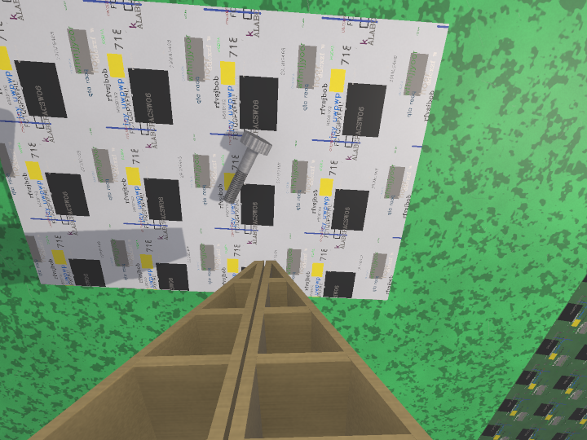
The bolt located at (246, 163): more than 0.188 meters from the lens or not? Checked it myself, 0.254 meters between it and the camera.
yes
